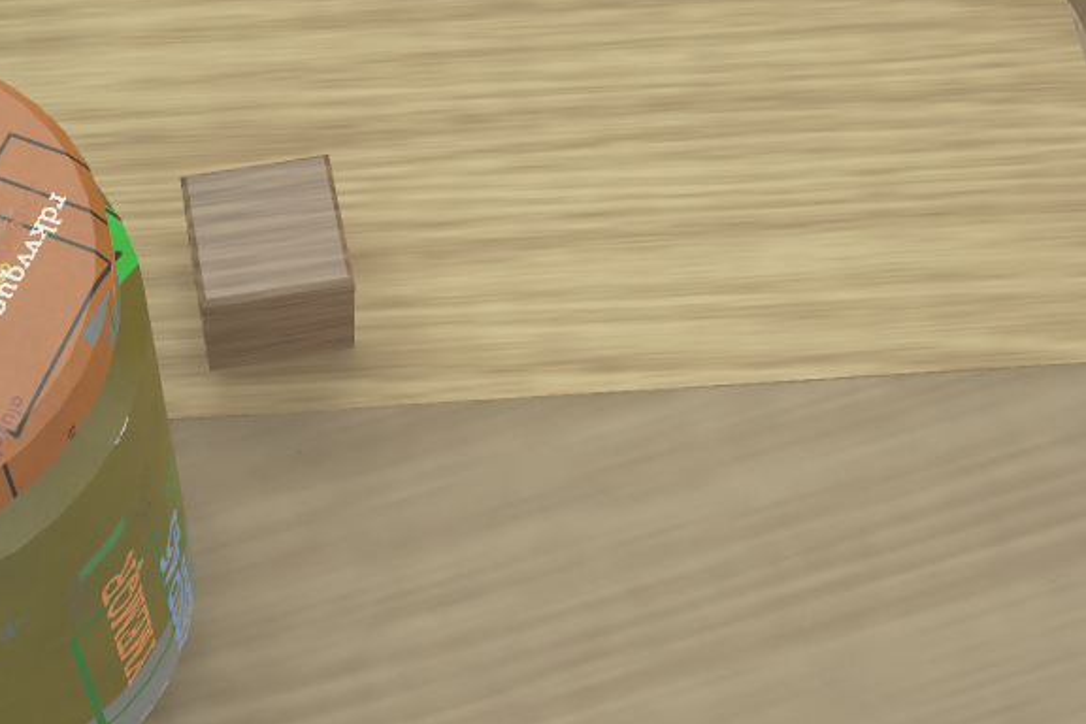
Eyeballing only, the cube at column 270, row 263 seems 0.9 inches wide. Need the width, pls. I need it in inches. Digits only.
1.1

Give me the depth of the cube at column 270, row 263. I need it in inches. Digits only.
15.5

